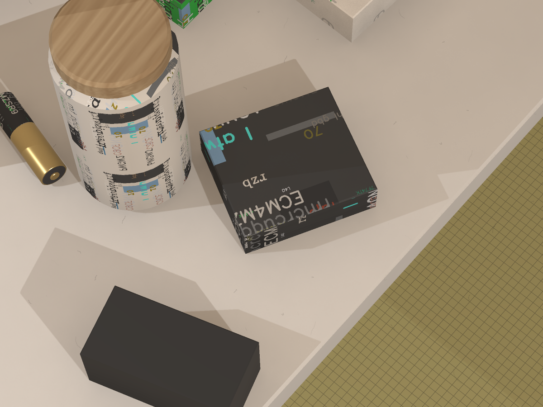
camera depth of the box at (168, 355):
82.7 cm.
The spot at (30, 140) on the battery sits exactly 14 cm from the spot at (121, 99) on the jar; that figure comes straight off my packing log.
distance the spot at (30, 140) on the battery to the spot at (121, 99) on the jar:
14 cm.
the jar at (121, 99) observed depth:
79.8 cm.
